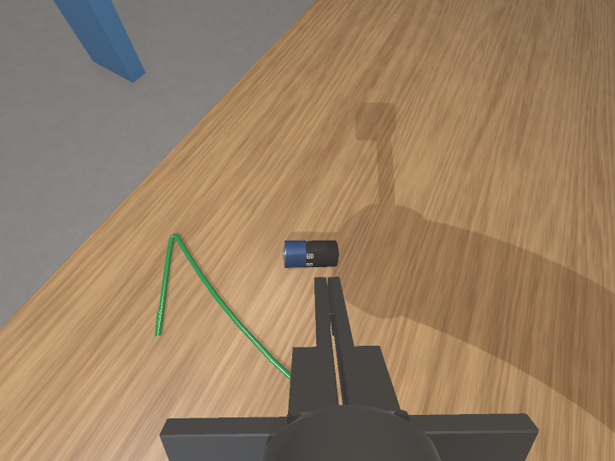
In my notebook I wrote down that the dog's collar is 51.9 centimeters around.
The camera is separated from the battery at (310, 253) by 23.2 centimeters.
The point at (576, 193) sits 34.8 centimeters from the camera.
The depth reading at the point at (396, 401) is 9.2 centimeters.
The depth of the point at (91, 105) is 131.1 centimeters.
